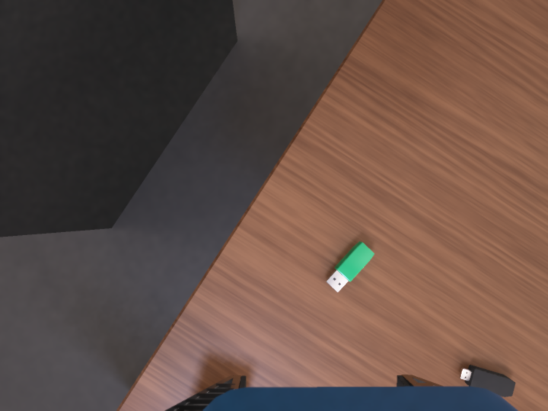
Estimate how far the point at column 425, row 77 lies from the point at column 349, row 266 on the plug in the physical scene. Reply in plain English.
Looks like 16.1 centimeters.
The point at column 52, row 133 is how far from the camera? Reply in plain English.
It's about 45.2 centimeters away.
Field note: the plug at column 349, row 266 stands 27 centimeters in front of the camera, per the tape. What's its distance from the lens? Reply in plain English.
That's given as 27 centimeters.
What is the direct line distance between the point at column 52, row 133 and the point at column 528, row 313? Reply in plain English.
61.6 centimeters
